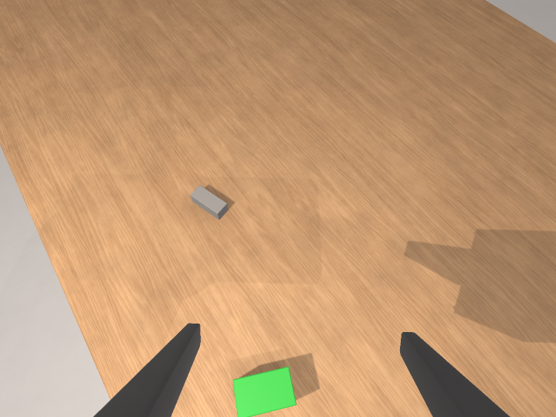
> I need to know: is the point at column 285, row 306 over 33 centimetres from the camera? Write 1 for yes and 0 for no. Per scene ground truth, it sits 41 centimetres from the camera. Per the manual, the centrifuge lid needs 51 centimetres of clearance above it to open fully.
1
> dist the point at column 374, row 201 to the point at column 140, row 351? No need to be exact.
37 centimetres
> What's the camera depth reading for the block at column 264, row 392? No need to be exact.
32 centimetres
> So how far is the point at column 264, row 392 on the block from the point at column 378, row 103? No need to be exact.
50 centimetres
